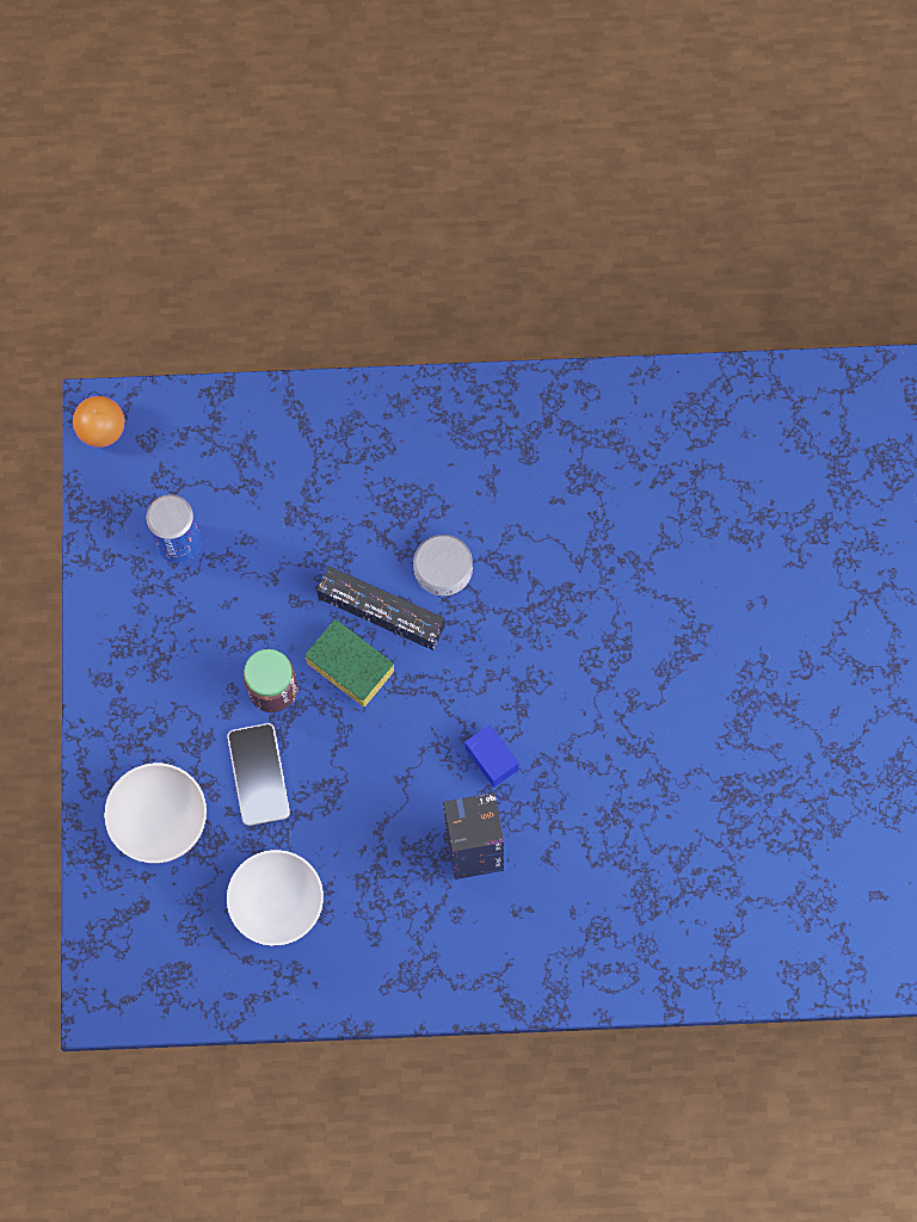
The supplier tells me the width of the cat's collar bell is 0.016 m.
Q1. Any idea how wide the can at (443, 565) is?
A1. Just about 0.08 m.

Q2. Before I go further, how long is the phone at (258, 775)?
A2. 0.14 m.

